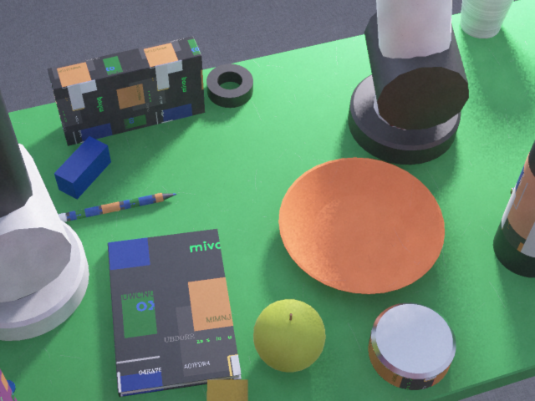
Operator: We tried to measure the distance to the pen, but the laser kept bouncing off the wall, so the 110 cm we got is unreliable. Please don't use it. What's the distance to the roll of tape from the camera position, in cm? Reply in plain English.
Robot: The distance between the lens and the roll of tape is 106.8 cm.
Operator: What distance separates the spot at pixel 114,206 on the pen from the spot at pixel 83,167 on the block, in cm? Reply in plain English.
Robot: The vector from the spot at pixel 114,206 on the pen to the spot at pixel 83,167 on the block has a length of 5.8 cm.
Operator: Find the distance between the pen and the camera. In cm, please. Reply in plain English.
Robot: The depth of the pen is 97.6 cm.
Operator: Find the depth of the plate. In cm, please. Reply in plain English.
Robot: Relative to the camera, the plate sits at a depth of 97.3 cm.
